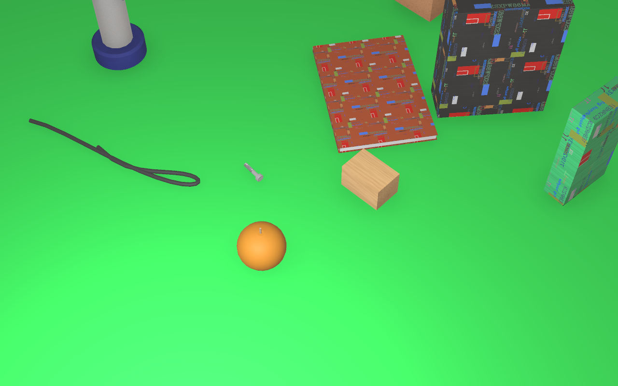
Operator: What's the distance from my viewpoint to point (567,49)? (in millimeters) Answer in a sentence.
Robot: Measured from the camera, point (567,49) is 1440 mm away.
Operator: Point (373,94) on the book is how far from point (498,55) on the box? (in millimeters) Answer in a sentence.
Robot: Point (498,55) on the box and point (373,94) on the book are 208 mm apart.
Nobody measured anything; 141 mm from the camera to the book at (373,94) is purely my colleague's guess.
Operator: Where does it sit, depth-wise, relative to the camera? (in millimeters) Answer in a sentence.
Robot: Relative to the camera, the book at (373,94) sits at a depth of 1365 mm.
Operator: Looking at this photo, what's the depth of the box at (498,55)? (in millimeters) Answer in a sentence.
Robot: The distance between the lens and the box at (498,55) is 1253 mm.
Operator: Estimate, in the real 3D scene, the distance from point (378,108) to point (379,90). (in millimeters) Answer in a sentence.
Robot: Going straight from point (378,108) to point (379,90) covers 38 mm.
